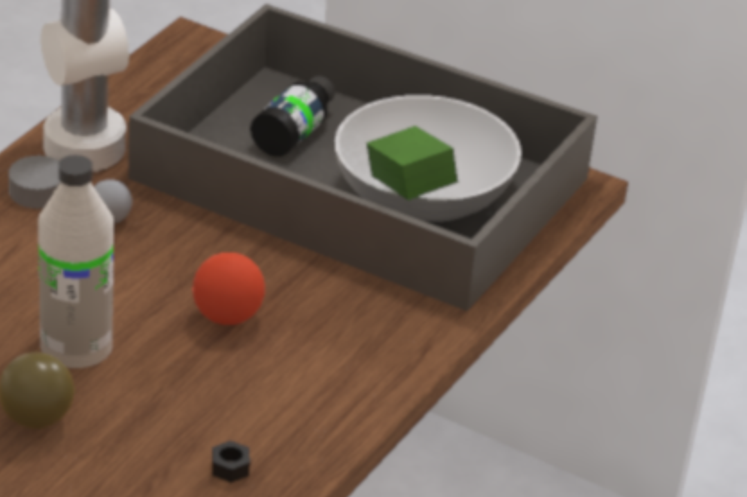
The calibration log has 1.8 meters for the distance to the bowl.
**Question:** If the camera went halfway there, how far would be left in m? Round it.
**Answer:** 0.9 meters

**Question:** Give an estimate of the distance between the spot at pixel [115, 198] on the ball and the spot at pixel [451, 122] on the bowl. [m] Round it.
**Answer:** 0.3 meters

